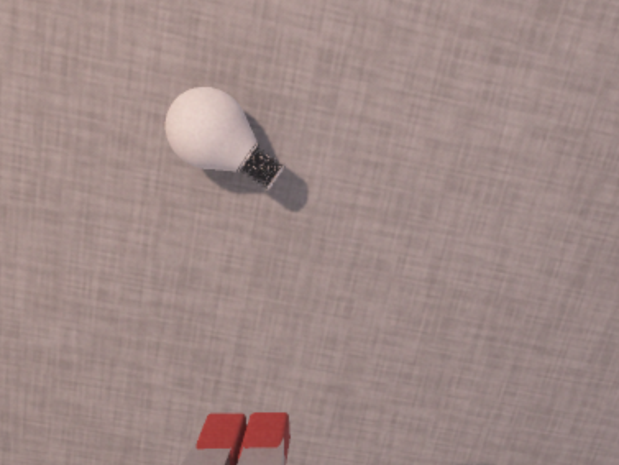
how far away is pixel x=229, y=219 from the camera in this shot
Roughly 29.3 cm.
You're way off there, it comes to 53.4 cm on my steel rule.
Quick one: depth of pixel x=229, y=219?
53.4 cm.
